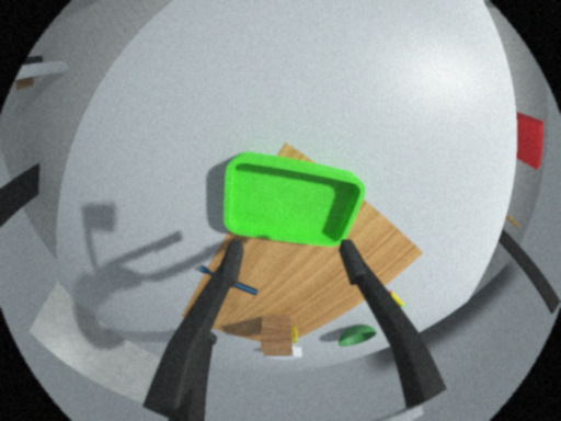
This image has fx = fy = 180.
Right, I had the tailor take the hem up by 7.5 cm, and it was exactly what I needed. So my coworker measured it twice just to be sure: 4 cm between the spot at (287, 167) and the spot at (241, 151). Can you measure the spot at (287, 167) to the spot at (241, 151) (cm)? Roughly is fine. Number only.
4
